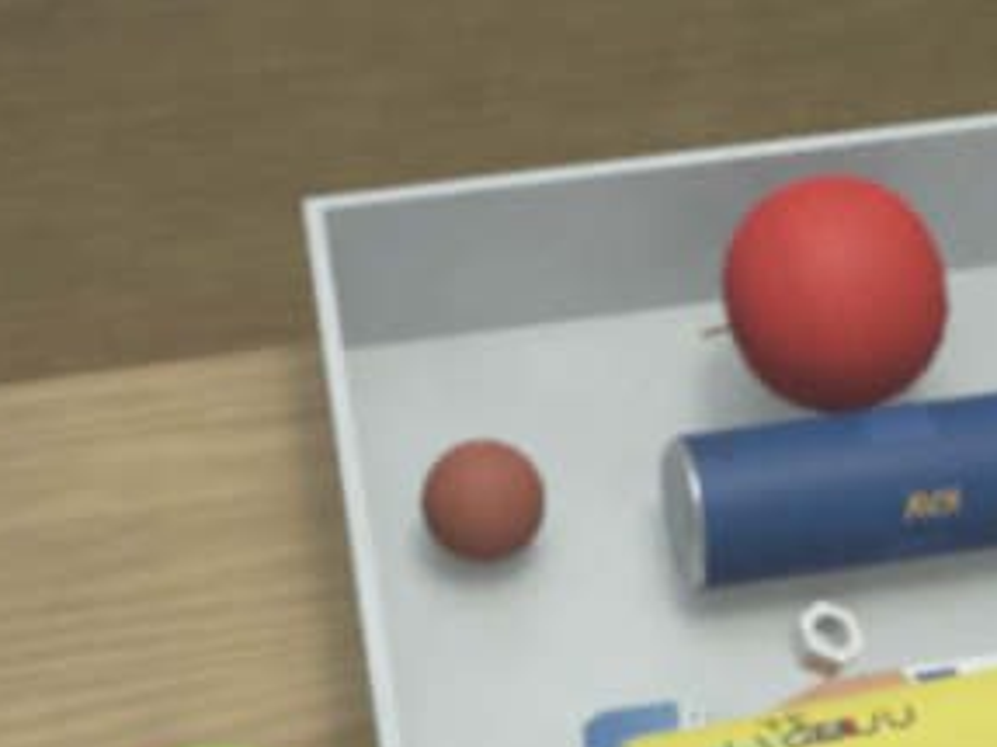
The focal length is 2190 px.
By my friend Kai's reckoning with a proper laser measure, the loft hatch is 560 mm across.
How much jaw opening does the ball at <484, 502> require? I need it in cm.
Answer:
4.1 cm
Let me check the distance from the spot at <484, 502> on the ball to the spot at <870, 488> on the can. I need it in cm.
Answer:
12.7 cm
